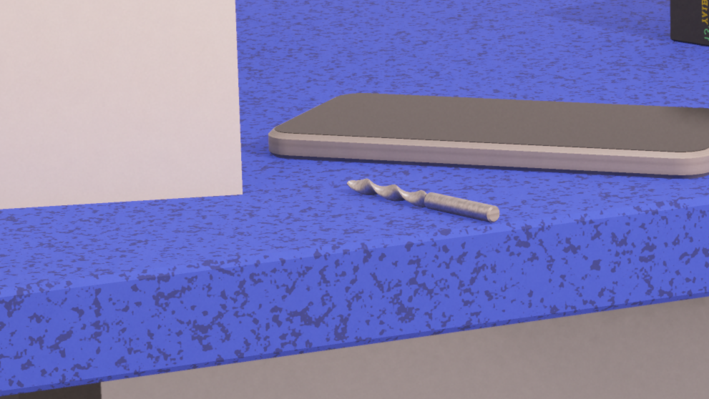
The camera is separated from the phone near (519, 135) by 125.9 centimeters.
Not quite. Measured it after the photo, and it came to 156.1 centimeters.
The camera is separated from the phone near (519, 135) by 156.1 centimeters.
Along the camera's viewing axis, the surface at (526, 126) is 157.8 centimeters out.
